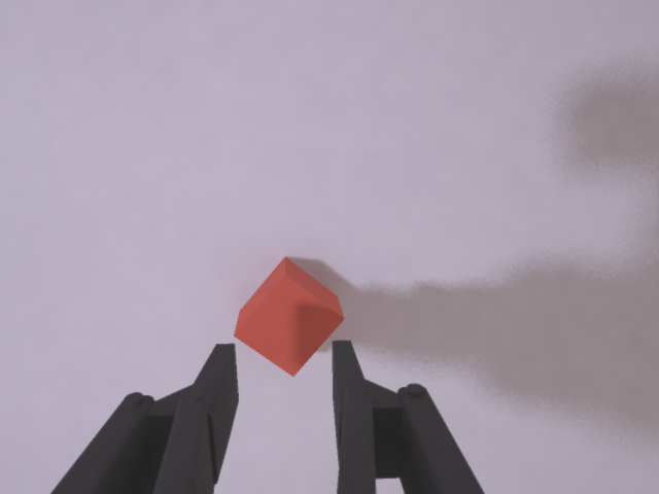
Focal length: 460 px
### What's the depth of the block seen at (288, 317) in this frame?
The range from the camera to the block seen at (288, 317) is 19.7 cm.

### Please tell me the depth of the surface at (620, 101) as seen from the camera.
In camera coordinates, the surface at (620, 101) has a depth of 21.5 cm.

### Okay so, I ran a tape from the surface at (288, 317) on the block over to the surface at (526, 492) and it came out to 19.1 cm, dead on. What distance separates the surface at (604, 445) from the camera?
The camera is separated from the surface at (604, 445) by 26.6 cm.

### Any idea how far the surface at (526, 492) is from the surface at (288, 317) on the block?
Measured in 3D, the distance from the surface at (288, 317) on the block to the surface at (526, 492) is 19.1 cm.

